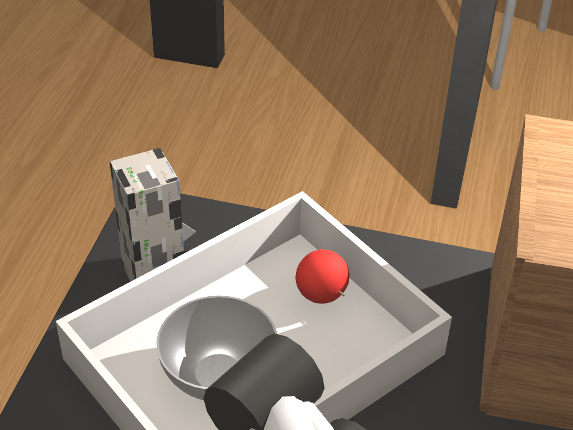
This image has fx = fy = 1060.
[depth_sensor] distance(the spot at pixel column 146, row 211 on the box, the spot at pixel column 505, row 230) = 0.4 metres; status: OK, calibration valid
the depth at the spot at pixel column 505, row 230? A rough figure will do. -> 1.2 metres
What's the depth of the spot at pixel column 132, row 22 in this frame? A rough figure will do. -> 3 metres
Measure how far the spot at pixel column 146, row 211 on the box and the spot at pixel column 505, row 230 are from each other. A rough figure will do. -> 0.4 metres
